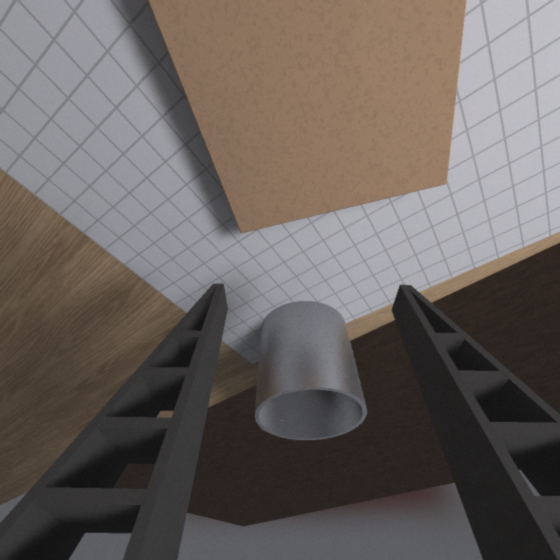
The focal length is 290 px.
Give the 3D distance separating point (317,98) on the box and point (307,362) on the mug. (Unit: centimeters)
16.2
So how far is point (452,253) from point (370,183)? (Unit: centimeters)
11
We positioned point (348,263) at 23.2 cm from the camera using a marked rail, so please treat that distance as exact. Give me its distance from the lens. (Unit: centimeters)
23.2
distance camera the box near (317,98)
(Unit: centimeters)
13.7
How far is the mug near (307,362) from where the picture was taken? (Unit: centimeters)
20.8
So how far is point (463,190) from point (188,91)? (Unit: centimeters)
18
